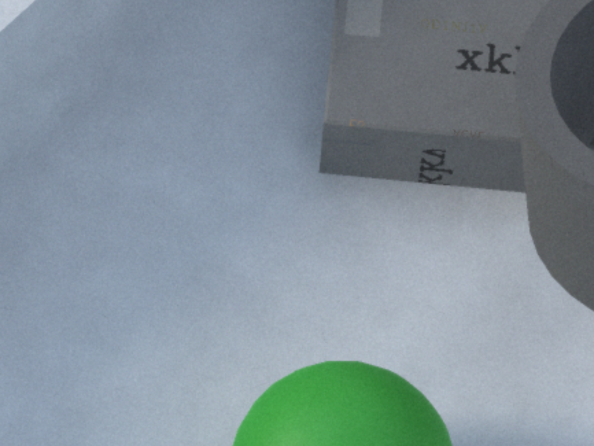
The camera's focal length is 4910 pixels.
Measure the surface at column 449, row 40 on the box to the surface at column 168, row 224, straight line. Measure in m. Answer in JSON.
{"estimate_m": 0.09}
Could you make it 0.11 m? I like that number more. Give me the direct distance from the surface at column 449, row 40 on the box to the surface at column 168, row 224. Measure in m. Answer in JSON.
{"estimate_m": 0.09}
